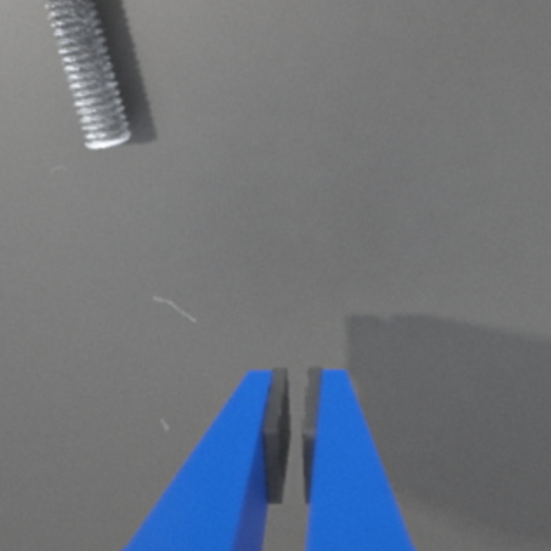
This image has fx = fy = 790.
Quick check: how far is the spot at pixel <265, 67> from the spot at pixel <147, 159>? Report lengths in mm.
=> Roughly 27 mm
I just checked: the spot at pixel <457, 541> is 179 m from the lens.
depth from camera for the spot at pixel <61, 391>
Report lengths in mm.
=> Roughly 167 mm
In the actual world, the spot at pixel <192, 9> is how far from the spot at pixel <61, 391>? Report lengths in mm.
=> Roughly 82 mm
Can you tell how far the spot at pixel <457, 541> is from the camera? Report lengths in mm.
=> It looks closer to 179 mm, so I'd double-check that 179 m.
